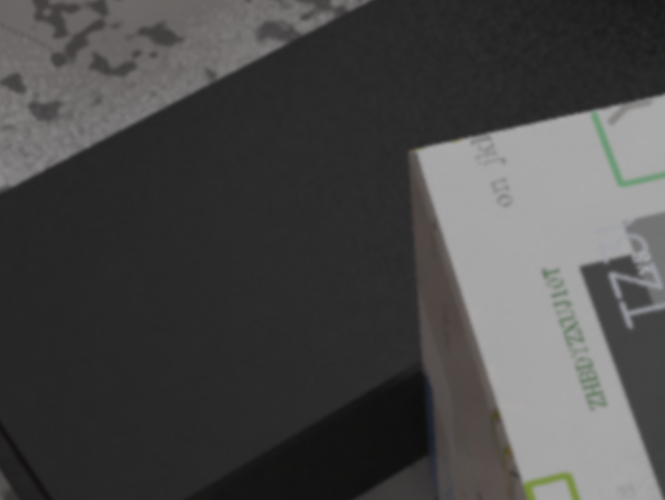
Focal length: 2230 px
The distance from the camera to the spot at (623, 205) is 25.8 centimeters.
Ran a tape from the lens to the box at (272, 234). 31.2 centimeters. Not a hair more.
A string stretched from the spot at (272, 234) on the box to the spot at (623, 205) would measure 7.6 centimeters.
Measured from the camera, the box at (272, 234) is 31.2 centimeters away.
